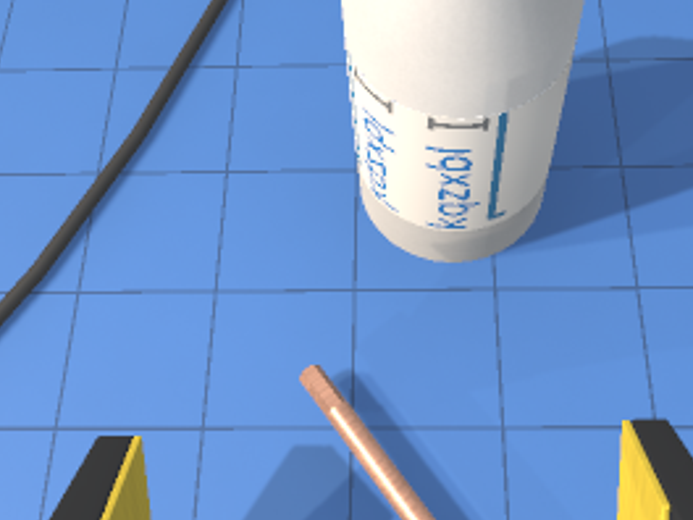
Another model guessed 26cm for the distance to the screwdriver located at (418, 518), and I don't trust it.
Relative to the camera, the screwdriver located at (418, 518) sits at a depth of 19cm.
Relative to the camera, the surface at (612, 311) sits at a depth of 22cm.
